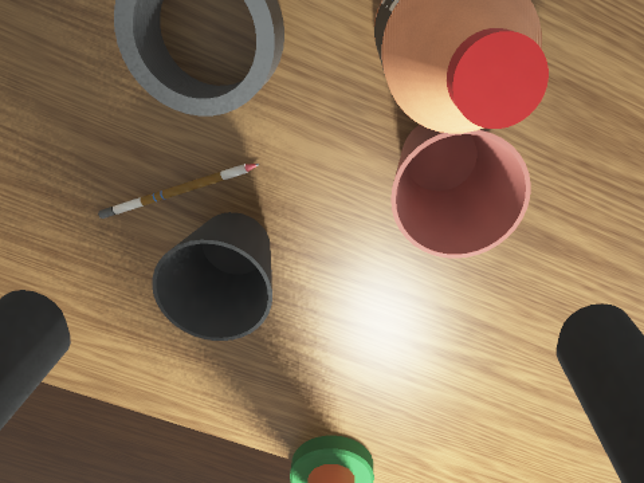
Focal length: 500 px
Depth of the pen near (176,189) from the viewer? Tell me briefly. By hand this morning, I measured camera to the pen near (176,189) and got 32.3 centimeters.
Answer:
The pen near (176,189) sits 32.3 centimeters from the camera.
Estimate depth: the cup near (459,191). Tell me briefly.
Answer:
The cup near (459,191) is at a depth of 30.7 centimeters.
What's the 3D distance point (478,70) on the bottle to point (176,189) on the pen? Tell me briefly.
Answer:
Going straight from point (478,70) on the bottle to point (176,189) on the pen covers 23.9 centimeters.
